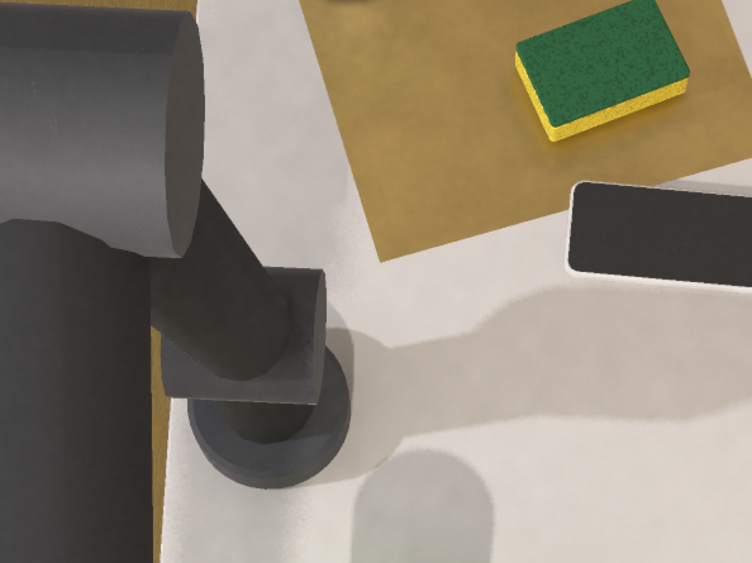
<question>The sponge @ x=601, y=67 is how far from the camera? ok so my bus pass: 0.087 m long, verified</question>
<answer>about 1.36 m</answer>
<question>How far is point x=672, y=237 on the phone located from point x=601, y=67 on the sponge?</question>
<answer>about 0.13 m</answer>
